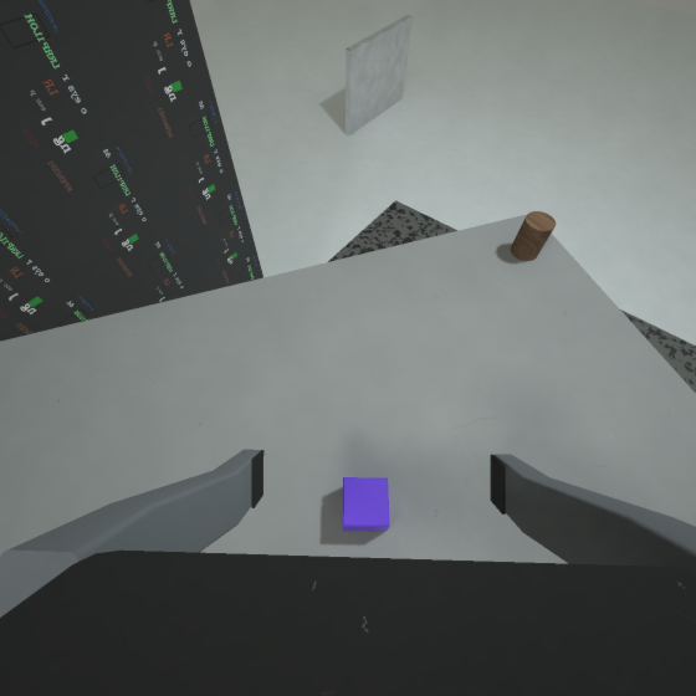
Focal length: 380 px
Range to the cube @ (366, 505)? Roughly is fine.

25 cm

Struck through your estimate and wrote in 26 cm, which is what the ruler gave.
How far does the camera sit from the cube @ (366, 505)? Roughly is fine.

26 cm

